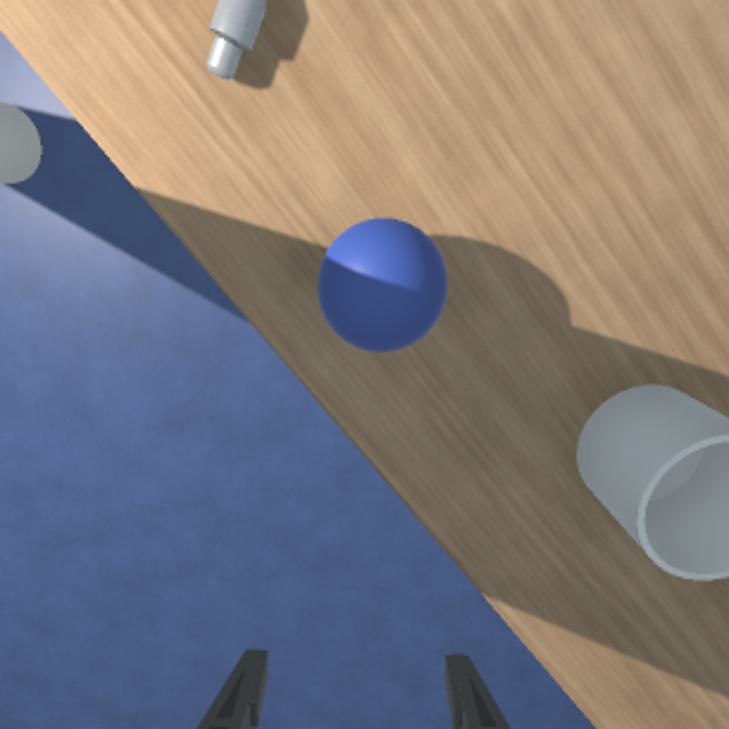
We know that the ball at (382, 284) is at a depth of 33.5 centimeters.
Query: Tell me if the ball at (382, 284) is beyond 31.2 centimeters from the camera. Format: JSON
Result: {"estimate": true}
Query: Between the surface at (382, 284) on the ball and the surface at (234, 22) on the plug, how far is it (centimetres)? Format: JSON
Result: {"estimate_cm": 14}
